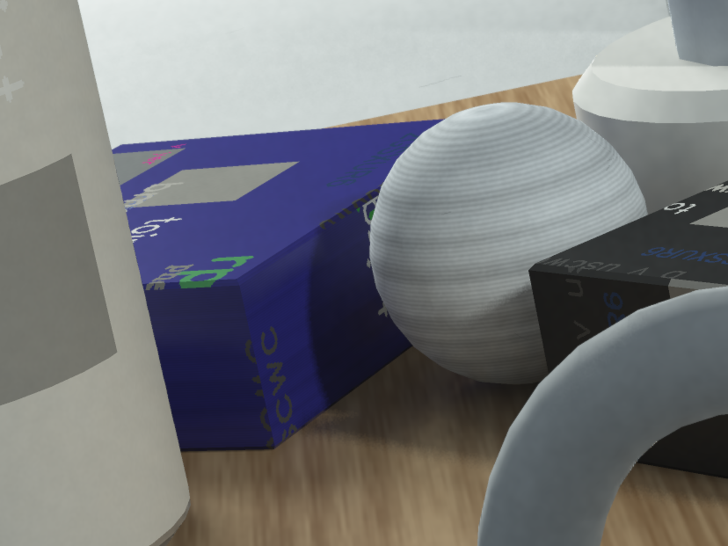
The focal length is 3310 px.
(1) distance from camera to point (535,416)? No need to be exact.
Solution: 10 inches
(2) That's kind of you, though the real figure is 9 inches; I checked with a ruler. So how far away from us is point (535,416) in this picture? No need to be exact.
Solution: 9 inches
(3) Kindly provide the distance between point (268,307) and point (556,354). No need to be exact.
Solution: 2 inches
